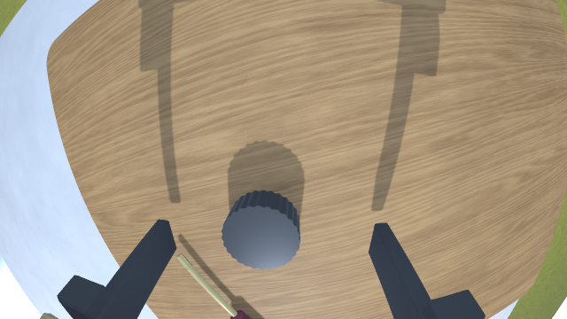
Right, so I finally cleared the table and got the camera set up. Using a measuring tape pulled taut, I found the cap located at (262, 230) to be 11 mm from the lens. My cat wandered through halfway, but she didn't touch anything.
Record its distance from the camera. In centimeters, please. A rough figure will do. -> I think there's been a mix-up: it looks like 11 centimeters, not 11 mm.
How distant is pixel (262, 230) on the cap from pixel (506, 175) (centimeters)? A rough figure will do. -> 16 centimeters
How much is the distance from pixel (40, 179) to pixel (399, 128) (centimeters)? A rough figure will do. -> 28 centimeters
